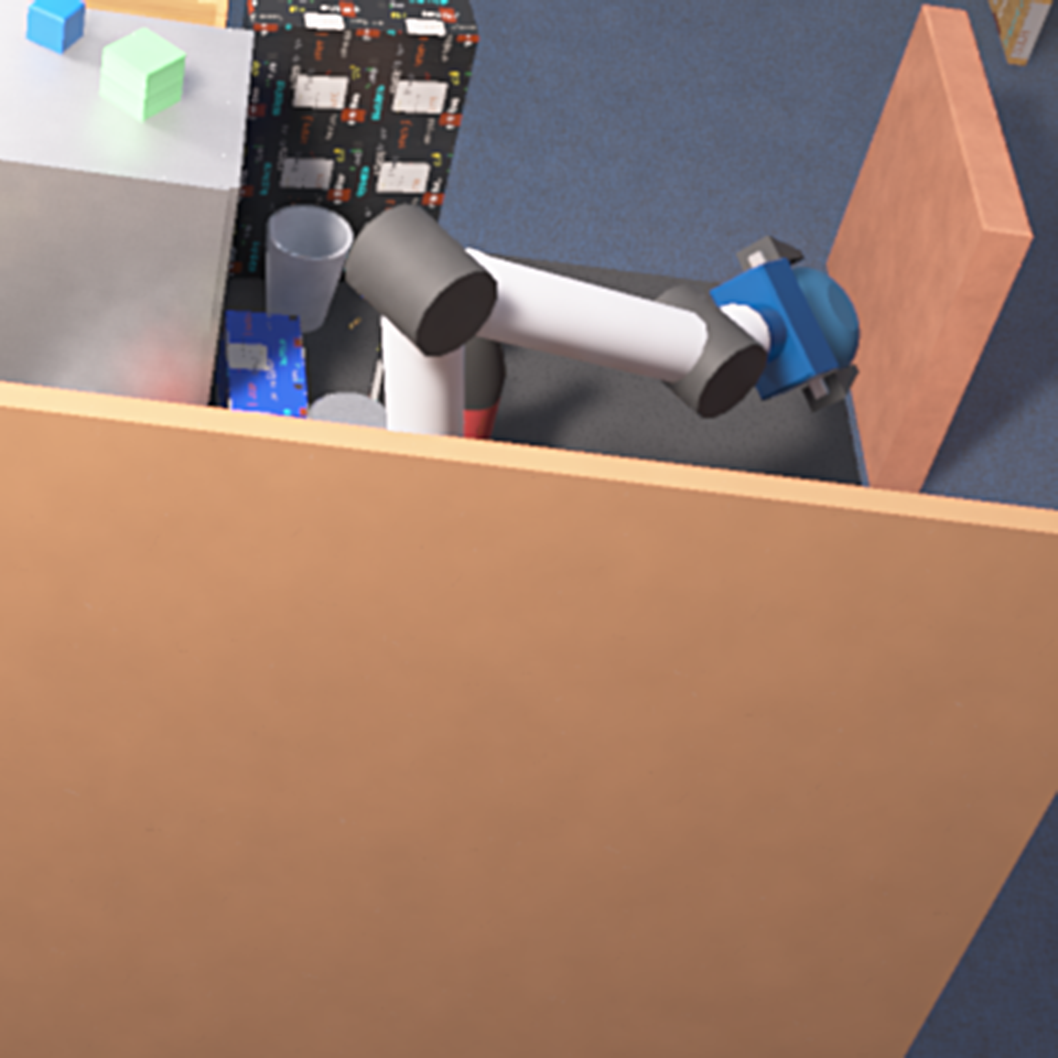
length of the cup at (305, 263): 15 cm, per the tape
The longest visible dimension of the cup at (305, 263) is 15 cm.
